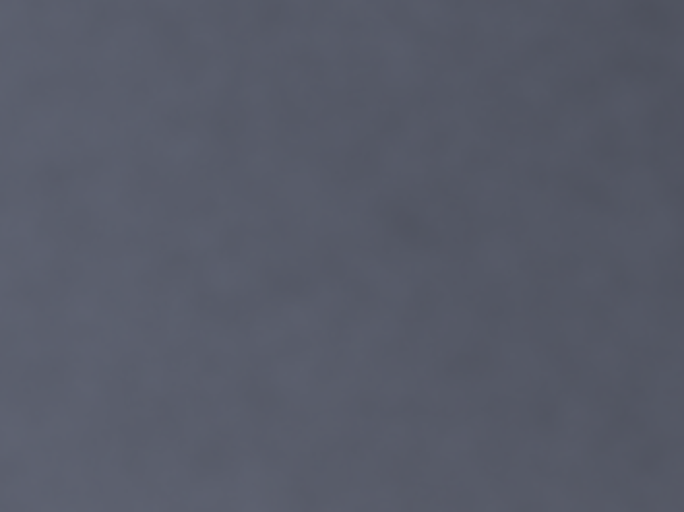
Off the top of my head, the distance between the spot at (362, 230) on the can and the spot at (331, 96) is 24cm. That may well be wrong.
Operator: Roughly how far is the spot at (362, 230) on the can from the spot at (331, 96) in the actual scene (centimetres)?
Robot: About 0.1cm
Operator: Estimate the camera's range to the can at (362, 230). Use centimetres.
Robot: About 0.8cm
